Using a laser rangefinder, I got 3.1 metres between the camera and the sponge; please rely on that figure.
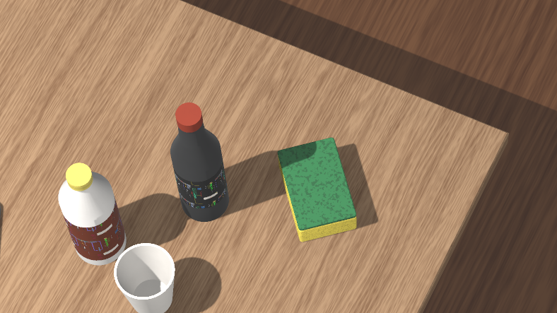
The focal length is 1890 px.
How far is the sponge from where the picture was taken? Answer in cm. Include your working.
Depth ≈ 310.0 cm, as given
No estimate is needed, so the answer is 310.0 cm.
